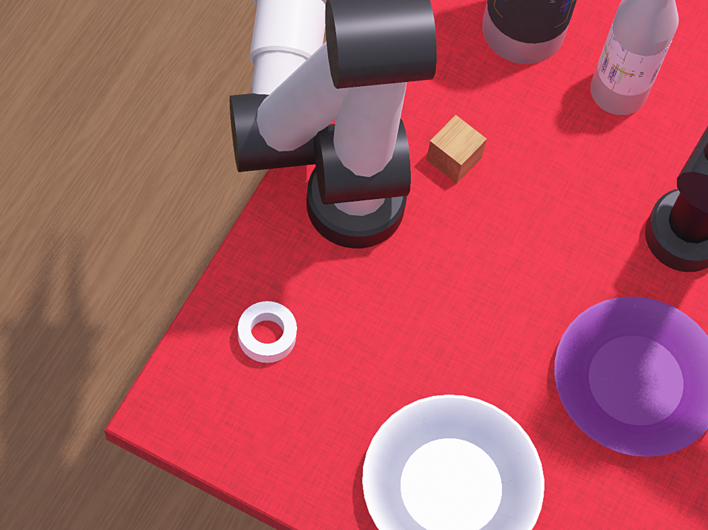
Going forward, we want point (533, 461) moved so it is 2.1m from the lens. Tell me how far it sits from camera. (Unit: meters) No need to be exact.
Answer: roughly 1.6m
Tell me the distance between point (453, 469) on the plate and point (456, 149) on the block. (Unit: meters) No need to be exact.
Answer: roughly 0.3m
